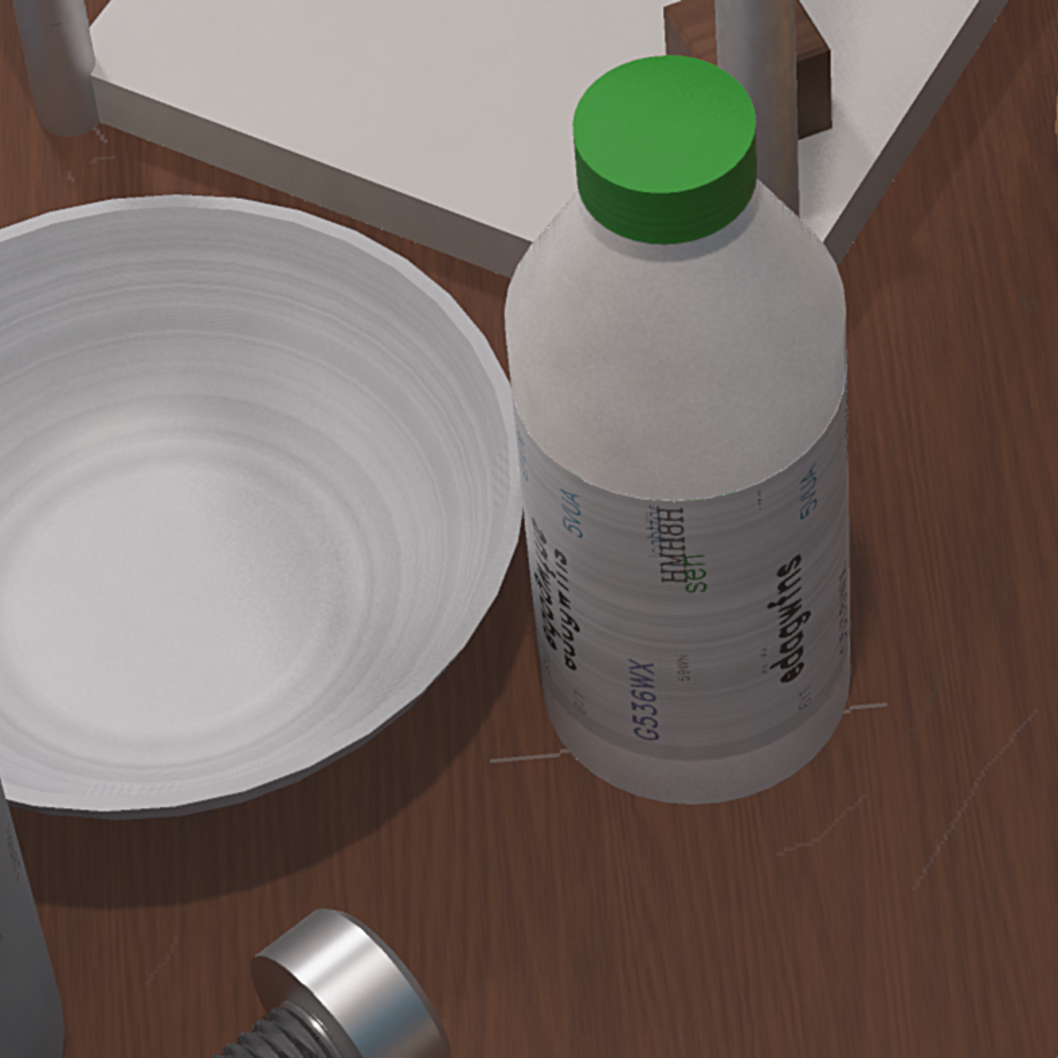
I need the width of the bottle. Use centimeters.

5.7 cm.

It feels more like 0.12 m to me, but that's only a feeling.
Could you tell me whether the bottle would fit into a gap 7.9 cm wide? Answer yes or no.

Yes.

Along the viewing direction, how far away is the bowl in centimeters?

92.9 cm.

